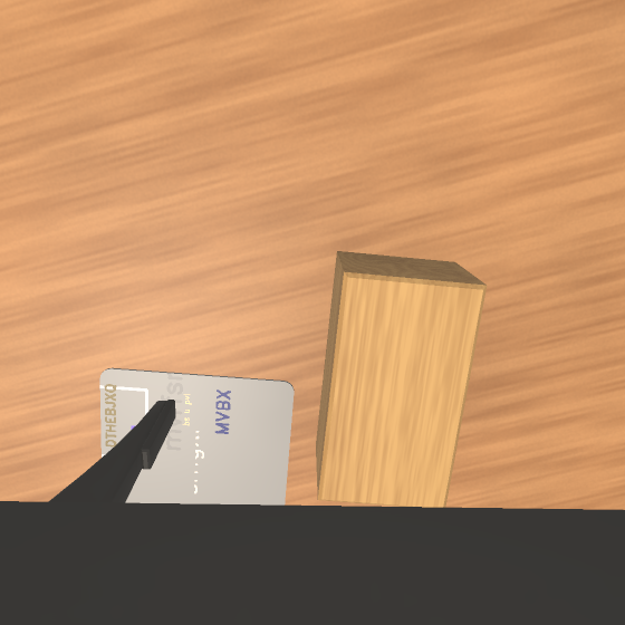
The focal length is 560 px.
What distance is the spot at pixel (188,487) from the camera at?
16.6 cm.
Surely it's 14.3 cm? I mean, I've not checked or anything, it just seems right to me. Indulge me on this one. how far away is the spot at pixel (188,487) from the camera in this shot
16.6 cm.
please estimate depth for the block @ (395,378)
12.8 cm.
